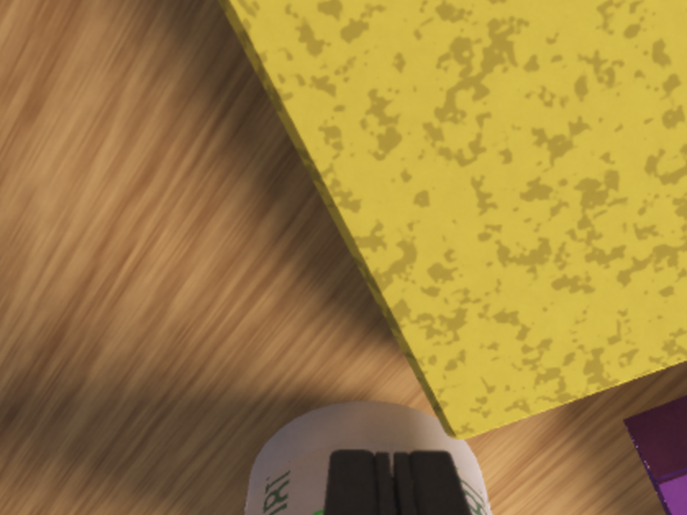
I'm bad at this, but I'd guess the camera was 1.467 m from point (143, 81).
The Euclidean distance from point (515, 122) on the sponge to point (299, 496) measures 0.088 m.
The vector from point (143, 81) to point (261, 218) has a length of 0.037 m.
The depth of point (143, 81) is 0.142 m.
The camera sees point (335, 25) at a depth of 0.112 m.
